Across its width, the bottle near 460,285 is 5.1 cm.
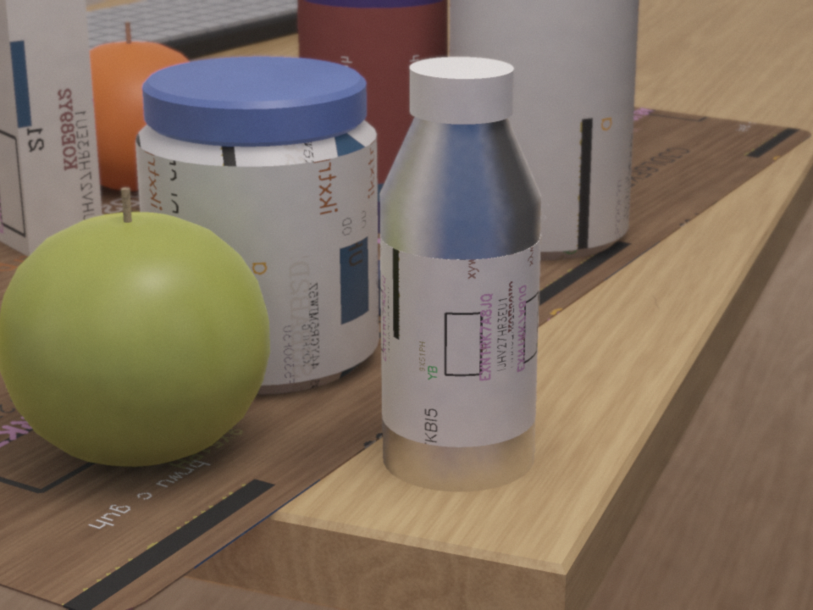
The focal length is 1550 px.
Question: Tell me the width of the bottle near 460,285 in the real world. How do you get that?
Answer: Actual size ~ 5.1 cm (given)
Answer: 5.1 cm
